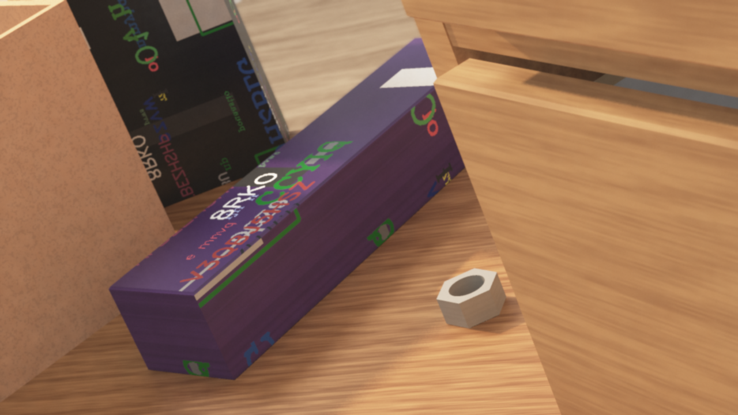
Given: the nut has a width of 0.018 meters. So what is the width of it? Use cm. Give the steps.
Actual size = 1.8 cm (given)
No estimate is needed, so the answer is 1.8 cm.
